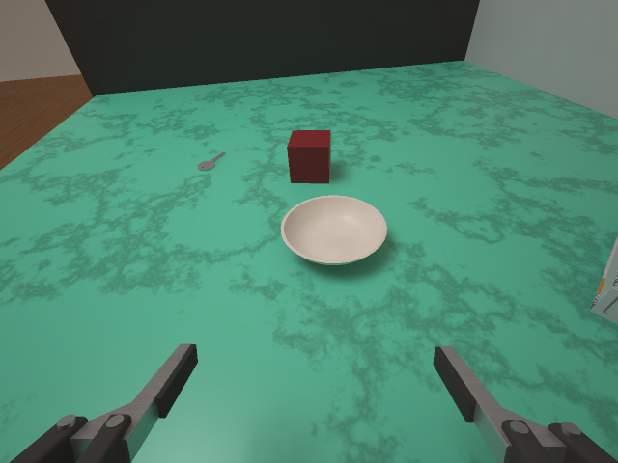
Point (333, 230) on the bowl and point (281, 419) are 18 cm apart.
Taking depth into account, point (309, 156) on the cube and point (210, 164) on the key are 16 cm apart.
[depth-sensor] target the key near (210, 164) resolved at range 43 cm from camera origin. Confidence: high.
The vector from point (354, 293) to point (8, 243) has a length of 37 cm.
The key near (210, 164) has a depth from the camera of 43 cm.
